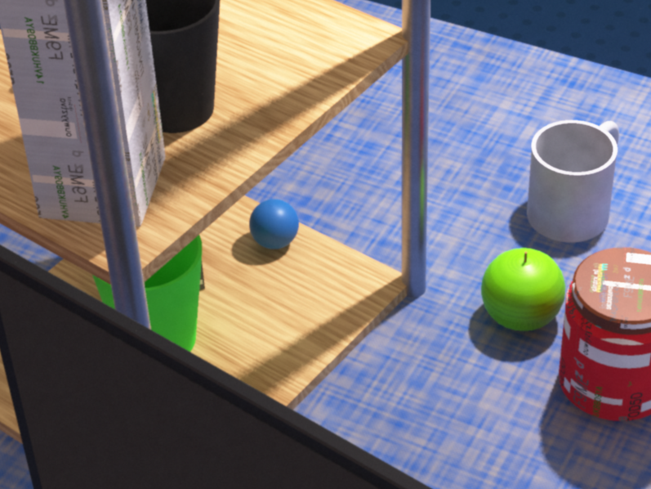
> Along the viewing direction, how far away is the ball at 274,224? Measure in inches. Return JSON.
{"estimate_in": 54.9}
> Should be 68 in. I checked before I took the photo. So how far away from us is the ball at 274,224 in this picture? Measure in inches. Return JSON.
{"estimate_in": 68}
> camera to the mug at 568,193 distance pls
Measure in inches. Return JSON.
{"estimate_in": 68.2}
